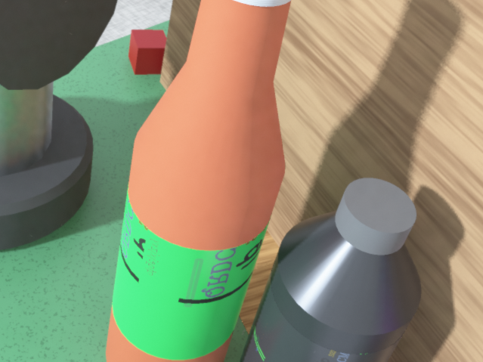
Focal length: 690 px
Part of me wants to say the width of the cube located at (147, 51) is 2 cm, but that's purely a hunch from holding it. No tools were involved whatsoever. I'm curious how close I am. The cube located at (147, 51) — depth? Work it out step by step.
Real size ≈ 2.8 cm
Endpoints: (128, 52), (163, 52)
Apparent size = 163 − 128 = 35 px
Depth = focal length × real size / apparent size = 690 × 2.8 / 35 = 55.2 cm
